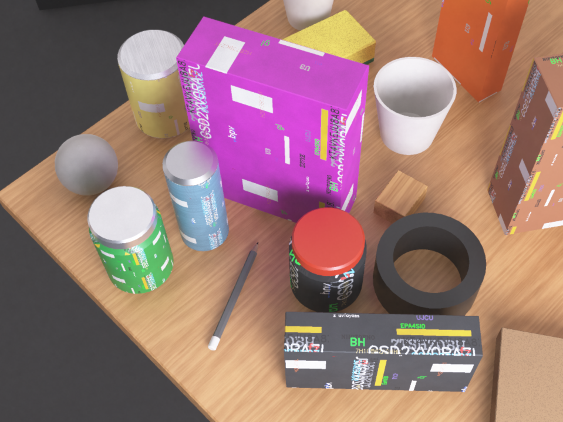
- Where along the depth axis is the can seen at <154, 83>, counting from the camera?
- About 84.7 centimetres
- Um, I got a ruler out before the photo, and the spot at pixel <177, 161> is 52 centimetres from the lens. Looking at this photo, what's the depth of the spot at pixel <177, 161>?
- 52 centimetres
